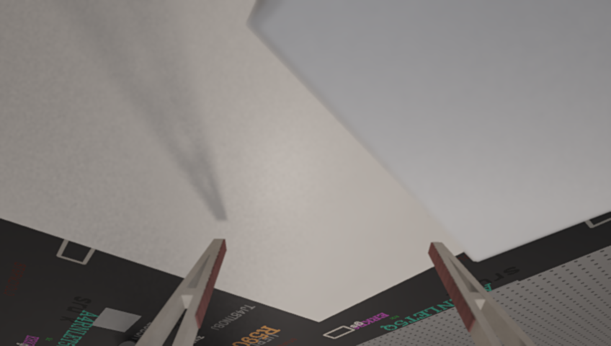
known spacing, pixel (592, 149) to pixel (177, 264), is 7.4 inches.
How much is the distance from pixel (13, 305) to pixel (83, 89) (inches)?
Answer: 8.4
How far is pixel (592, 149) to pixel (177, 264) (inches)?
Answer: 7.4
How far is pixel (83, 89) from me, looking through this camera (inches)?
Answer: 4
